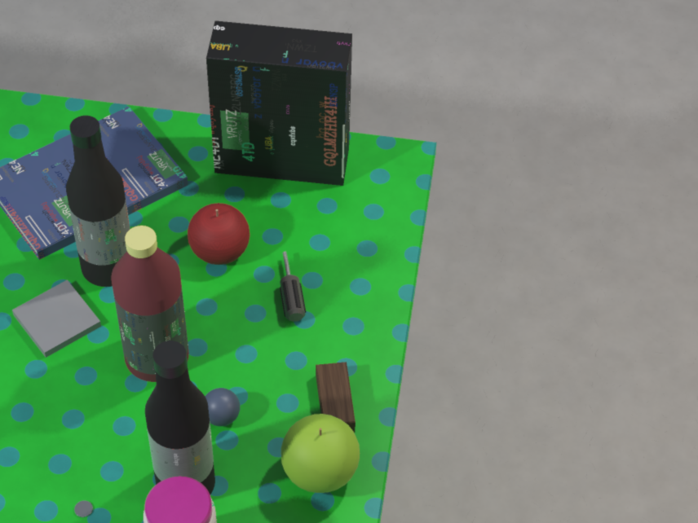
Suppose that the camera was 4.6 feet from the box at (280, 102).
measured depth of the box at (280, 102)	4.6 feet
